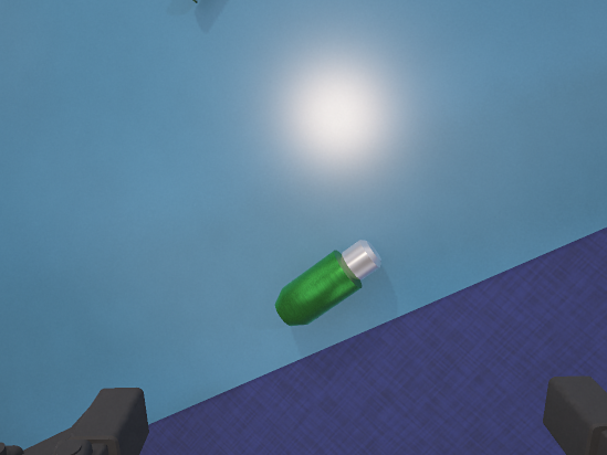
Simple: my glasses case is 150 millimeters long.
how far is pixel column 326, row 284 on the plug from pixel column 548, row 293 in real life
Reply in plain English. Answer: Estimated: 93 millimeters.
